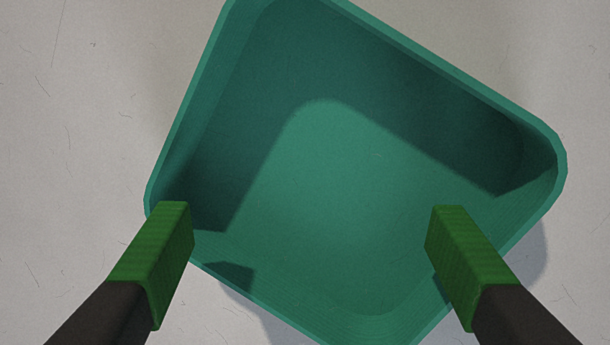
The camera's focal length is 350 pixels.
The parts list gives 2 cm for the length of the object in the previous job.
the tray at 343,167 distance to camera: 11.6 cm
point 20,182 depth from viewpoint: 14.9 cm
